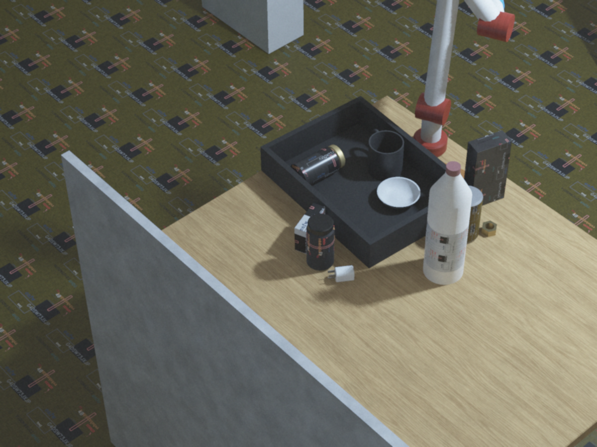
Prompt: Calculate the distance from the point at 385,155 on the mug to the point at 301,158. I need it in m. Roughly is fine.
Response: approx 0.2 metres

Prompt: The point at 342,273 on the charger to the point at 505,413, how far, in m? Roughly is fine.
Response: Approximately 0.5 metres.

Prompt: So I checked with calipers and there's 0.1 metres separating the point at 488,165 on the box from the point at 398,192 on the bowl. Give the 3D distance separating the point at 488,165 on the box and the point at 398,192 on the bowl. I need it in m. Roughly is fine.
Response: The answer is 0.1 metres.

